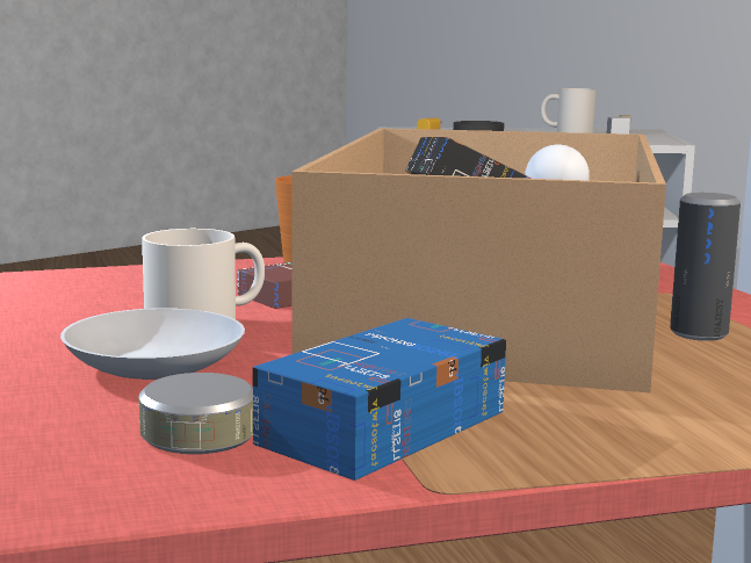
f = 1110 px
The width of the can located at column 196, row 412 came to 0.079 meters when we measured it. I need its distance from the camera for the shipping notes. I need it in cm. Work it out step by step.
Real span ≈ 7.9 cm (as stated)
Endpoints: (139, 413), (252, 413)
Span in pixels = 252 − 139 = 113 px
Depth = focal length × real span / span in pixels = 1110 × 7.9 / 113 = 77.6 cm
